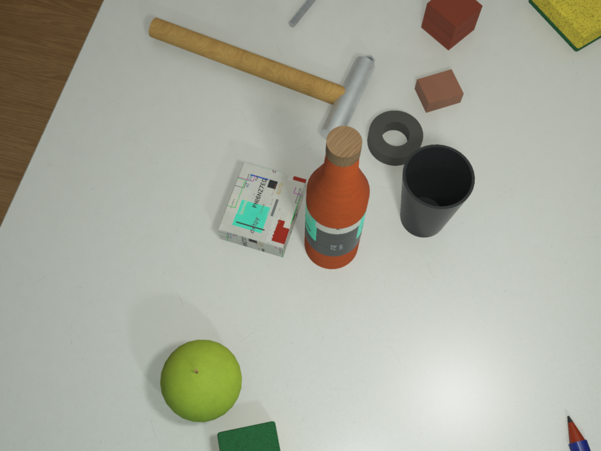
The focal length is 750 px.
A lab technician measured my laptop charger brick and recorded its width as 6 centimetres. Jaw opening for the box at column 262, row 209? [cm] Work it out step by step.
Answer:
Distance ≈ 81.9 cm
Opposite edges: (230, 198), (295, 219)
Apparent span = √((295 − 230)² + (219 − 198)²) = 68 px
True span = distance × apparent span ÷ focal length = 81.9 × 68 ÷ 750 = 7.4 cm
